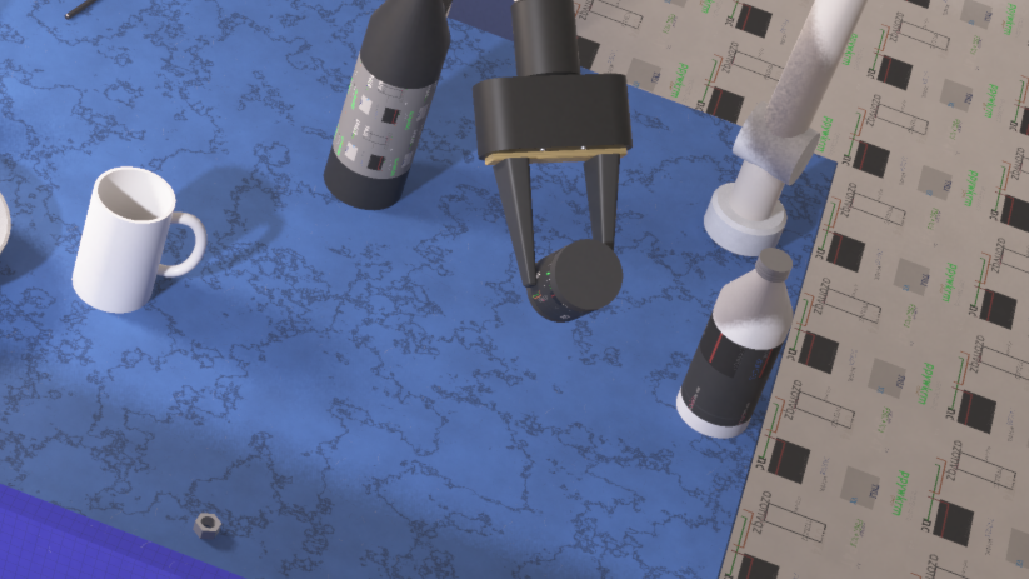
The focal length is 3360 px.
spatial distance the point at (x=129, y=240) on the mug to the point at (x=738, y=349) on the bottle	0.54 m.
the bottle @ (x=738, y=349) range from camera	2.92 m.
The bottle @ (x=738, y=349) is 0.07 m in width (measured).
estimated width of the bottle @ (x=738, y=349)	0.07 m.
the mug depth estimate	2.99 m.
